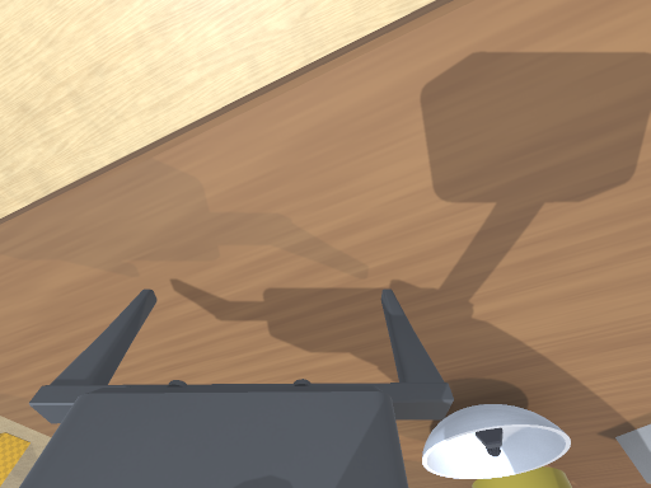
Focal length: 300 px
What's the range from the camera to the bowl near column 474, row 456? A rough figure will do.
That's 23 centimetres.
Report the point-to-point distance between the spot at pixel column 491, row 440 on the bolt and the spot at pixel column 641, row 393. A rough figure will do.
Just about 11 centimetres.
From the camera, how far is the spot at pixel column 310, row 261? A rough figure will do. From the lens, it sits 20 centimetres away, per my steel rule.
Based on your figure, 20 centimetres.
